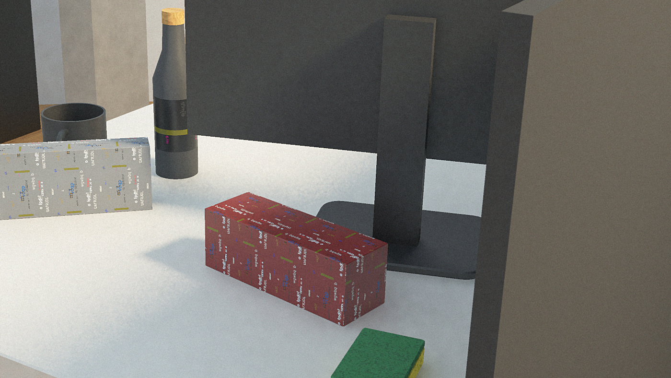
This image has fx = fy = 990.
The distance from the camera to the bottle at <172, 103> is 53 inches.
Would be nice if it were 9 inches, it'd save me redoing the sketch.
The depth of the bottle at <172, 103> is 53 inches.
